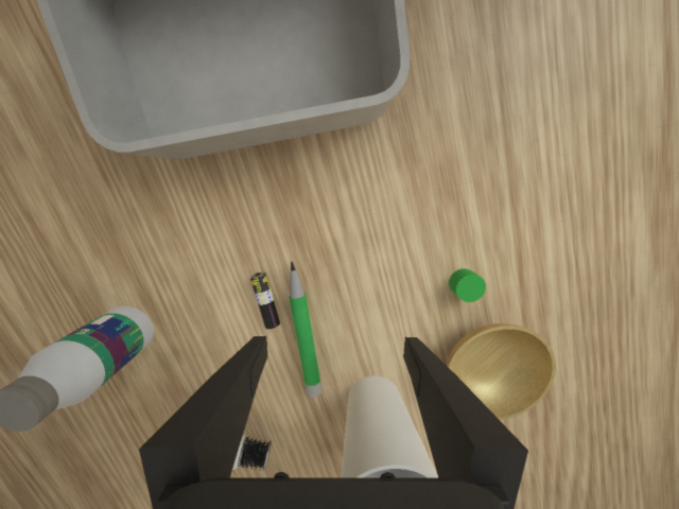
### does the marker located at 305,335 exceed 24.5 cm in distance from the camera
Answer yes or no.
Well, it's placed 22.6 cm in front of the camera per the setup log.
No

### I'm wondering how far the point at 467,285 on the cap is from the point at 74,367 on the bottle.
26 cm

